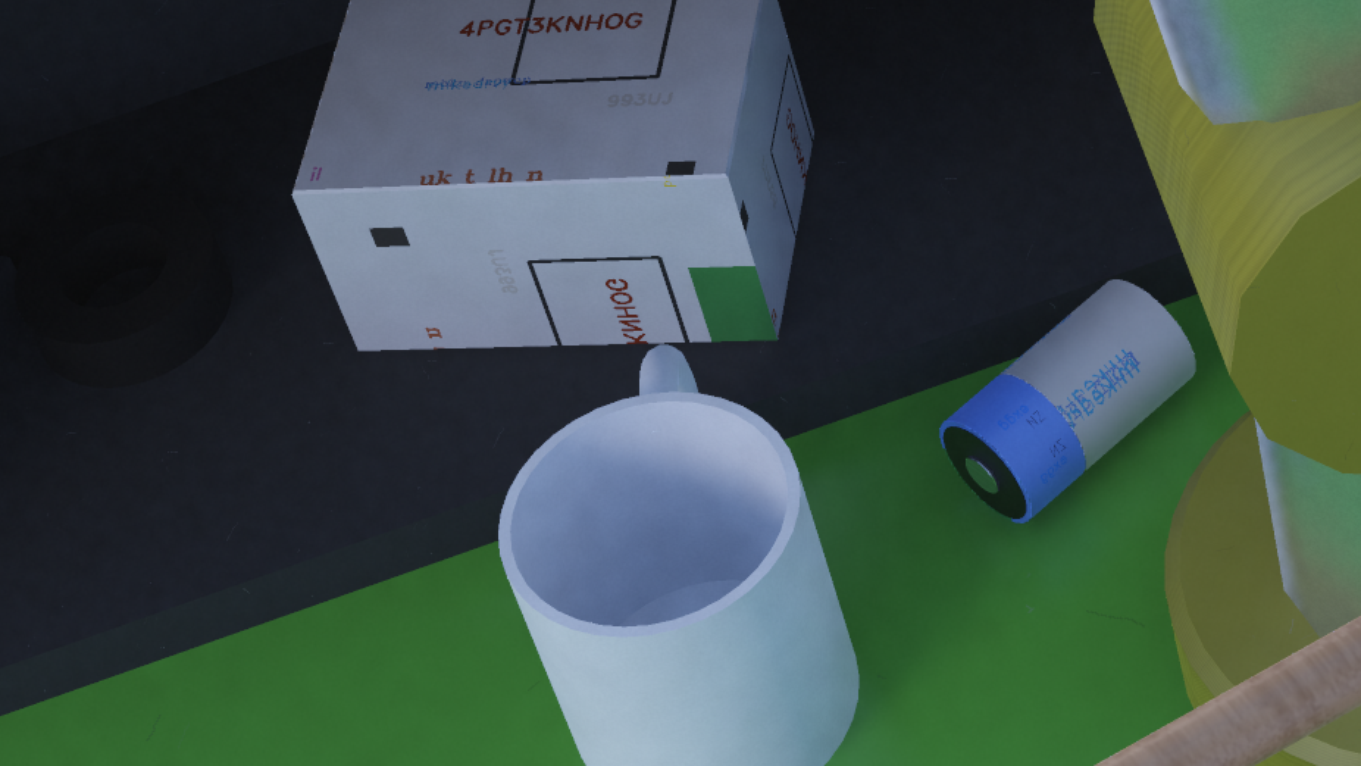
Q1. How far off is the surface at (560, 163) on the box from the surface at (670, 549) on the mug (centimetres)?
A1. ~10.4 centimetres

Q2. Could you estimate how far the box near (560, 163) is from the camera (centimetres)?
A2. Around 96.6 centimetres.

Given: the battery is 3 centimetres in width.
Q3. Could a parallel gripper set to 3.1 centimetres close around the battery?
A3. yes

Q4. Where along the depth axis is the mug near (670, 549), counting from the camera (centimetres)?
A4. Depth: 88.2 centimetres.

